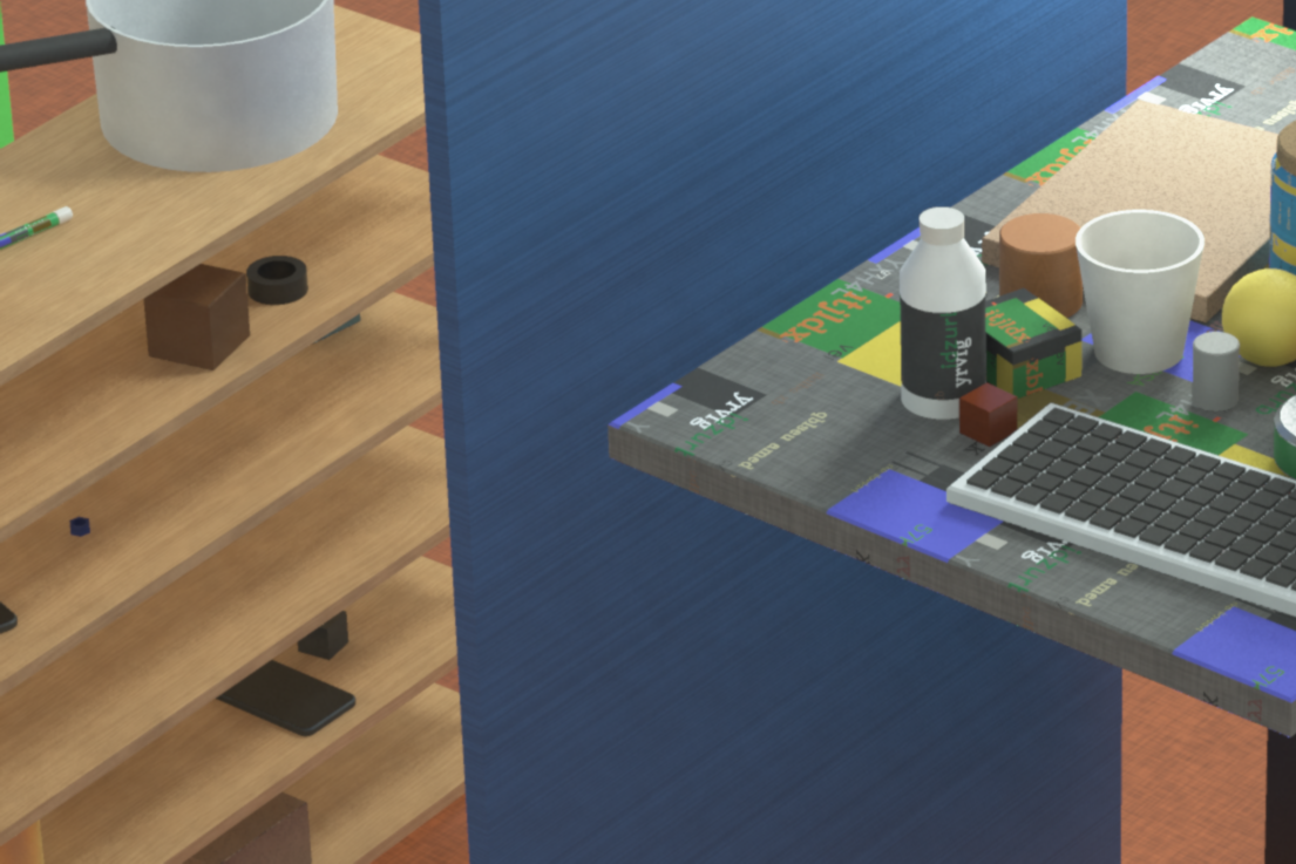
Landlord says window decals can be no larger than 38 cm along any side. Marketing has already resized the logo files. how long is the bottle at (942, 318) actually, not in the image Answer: About 15 cm
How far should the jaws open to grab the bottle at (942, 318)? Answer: About 6 cm
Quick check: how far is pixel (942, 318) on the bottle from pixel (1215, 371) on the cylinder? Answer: About 19 cm
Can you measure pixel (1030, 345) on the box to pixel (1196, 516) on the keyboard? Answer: About 22 cm
